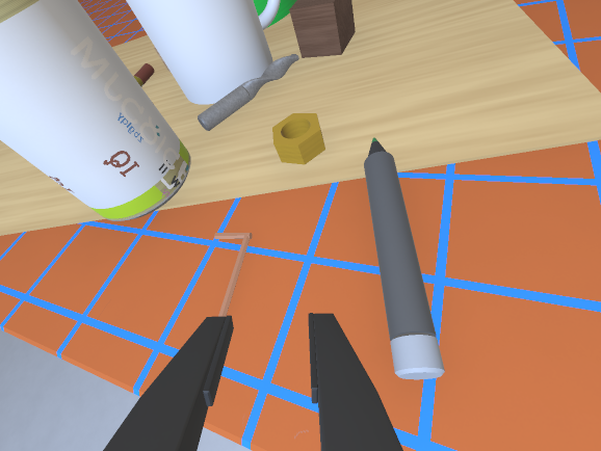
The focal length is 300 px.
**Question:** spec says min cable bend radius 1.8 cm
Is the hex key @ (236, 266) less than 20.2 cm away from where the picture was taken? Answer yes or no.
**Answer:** yes

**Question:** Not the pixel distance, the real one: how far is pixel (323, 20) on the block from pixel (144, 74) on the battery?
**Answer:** Looks like 18.9 cm.

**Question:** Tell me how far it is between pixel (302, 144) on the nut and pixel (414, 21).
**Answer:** Roughly 15.2 cm.

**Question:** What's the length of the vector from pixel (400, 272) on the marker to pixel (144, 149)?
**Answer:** ~13.6 cm

